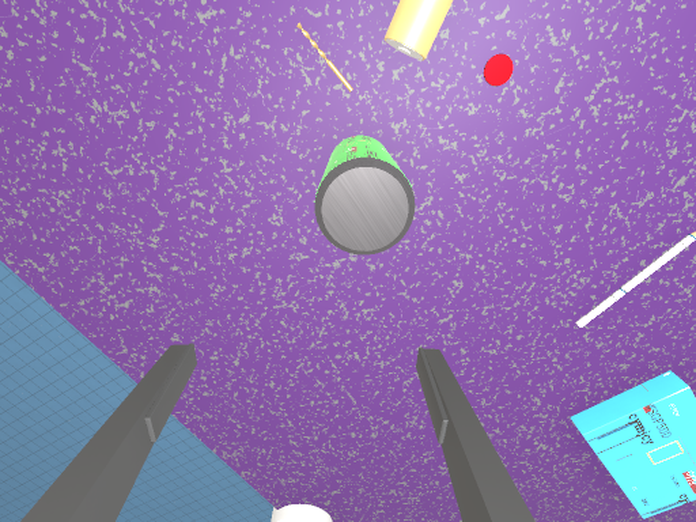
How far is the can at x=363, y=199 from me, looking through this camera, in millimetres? 180 millimetres
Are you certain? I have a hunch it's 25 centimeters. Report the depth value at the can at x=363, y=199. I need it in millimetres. 180 millimetres
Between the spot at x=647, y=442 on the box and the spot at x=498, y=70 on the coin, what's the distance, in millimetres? 441 millimetres
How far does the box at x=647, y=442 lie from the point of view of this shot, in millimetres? 403 millimetres
